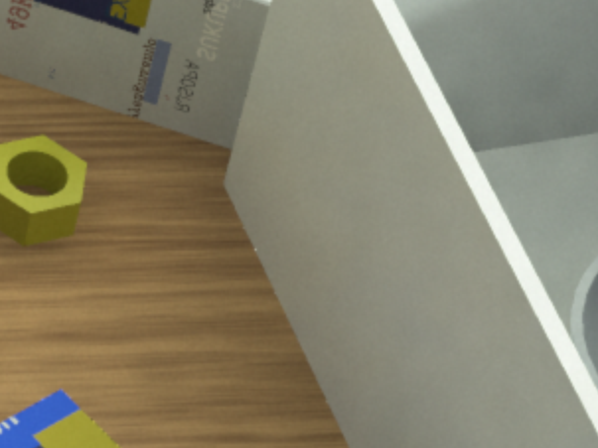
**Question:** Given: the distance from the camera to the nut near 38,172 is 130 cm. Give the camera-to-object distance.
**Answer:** 130 cm.

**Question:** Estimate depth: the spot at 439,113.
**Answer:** 118 cm.

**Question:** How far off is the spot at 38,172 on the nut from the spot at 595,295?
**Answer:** 15.6 cm.

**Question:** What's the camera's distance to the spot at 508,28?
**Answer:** 130.4 cm.

